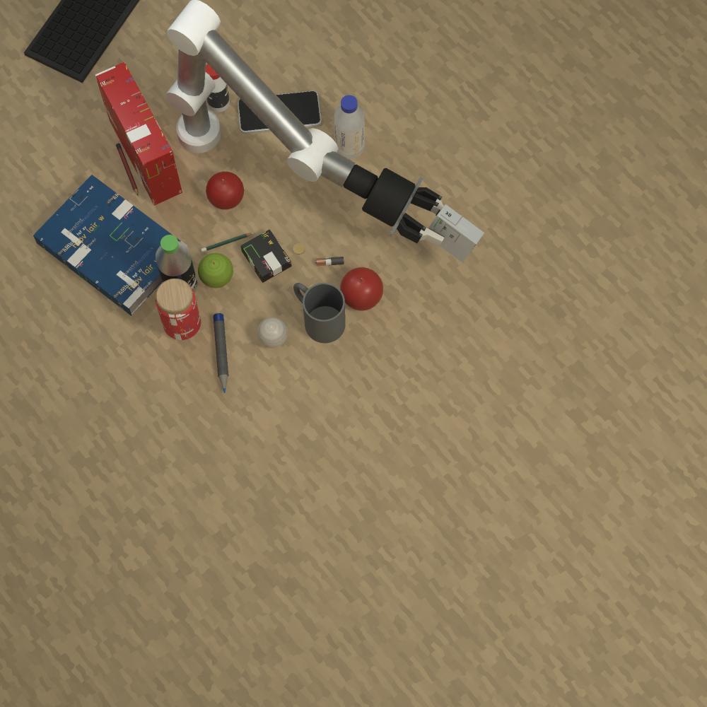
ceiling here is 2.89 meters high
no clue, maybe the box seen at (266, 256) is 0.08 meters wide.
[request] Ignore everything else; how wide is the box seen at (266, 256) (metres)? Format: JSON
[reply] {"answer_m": 0.06}
